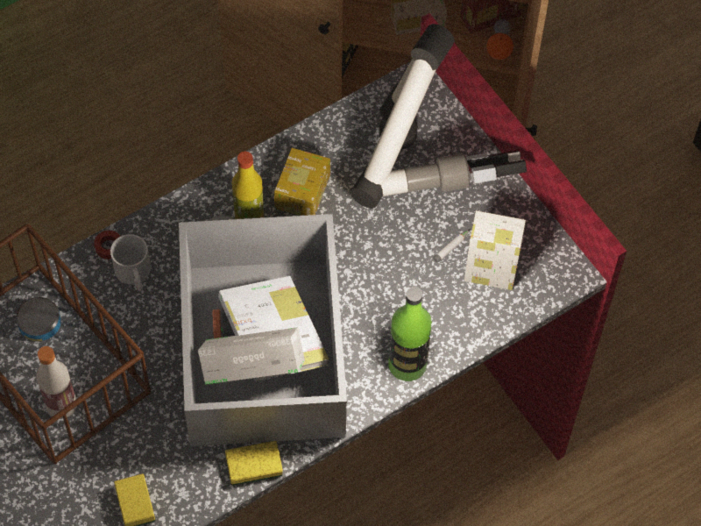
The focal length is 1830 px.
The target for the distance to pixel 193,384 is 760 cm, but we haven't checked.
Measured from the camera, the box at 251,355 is 342 cm away.
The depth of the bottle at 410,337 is 343 cm.
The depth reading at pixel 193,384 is 351 cm.
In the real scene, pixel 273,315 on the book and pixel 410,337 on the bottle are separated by 29 cm, point to point.
